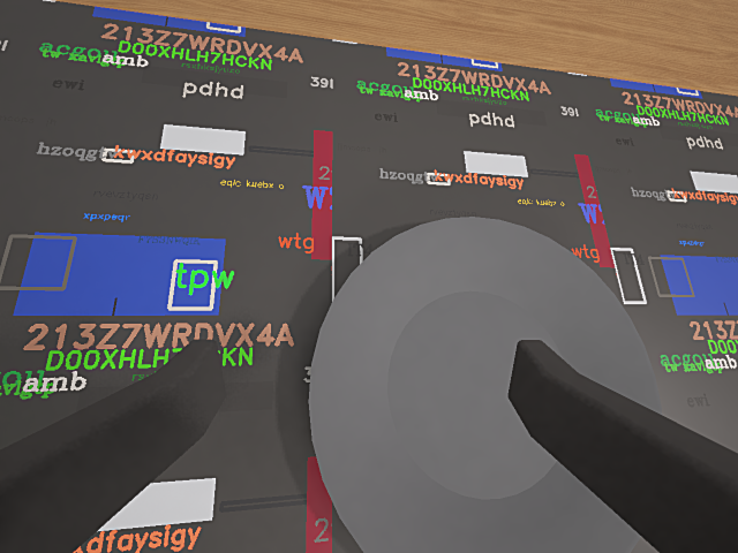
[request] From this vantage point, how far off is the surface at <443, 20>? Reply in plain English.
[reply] The surface at <443, 20> is at a depth of 48.6 in.
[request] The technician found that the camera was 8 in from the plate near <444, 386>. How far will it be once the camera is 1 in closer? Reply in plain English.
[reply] It works out to 7 in.
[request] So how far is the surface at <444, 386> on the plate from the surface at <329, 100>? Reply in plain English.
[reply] Going straight from the surface at <444, 386> on the plate to the surface at <329, 100> covers 8.6 in.
